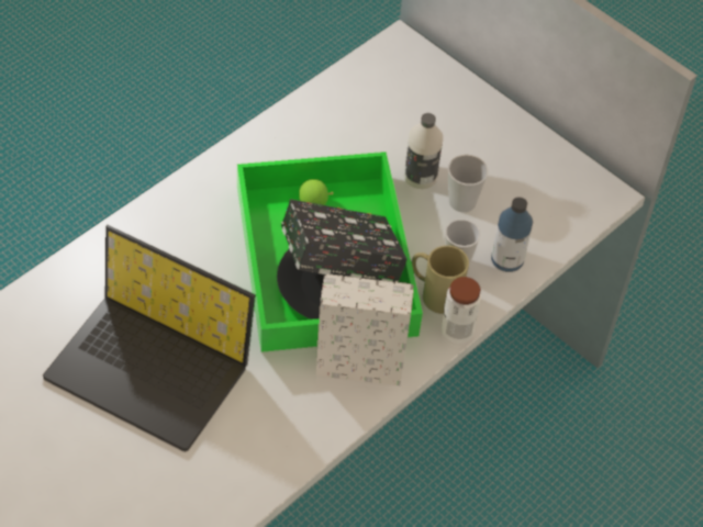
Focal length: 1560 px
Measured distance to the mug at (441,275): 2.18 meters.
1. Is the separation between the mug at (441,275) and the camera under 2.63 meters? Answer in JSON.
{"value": true}
